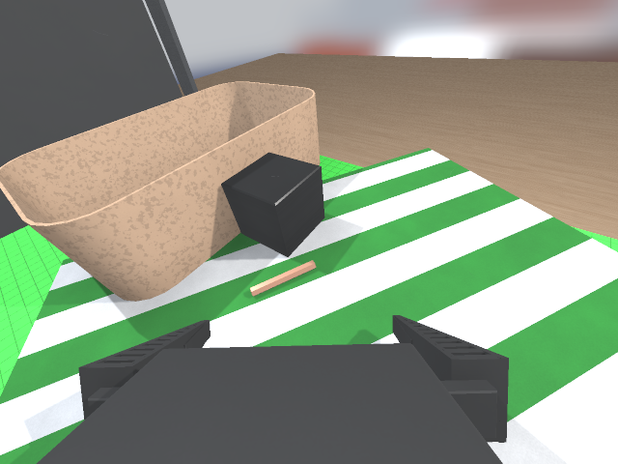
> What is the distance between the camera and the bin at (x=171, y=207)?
170 mm.
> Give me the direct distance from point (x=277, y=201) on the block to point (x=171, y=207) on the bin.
75 mm.
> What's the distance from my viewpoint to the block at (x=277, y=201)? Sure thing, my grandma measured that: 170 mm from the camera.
170 mm.
